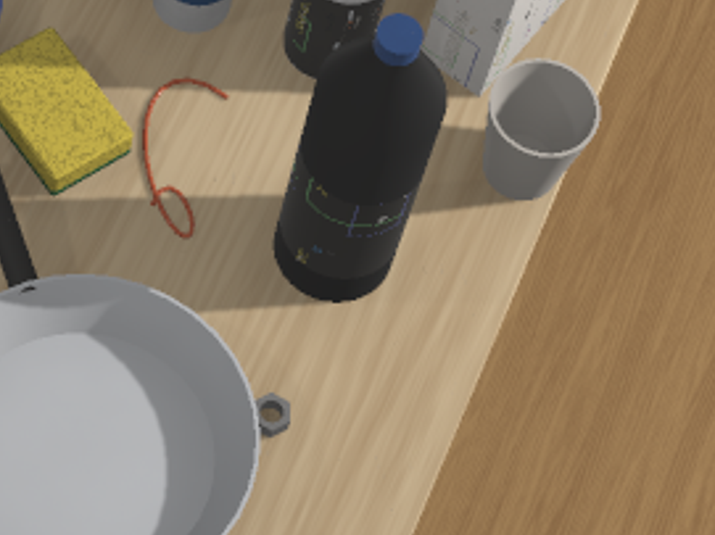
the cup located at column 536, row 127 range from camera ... 7.4 ft
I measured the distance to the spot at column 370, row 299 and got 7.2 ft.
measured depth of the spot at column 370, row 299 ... 7.2 ft
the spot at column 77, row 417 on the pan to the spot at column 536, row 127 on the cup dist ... 1.4 ft
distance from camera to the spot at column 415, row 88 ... 6.4 ft
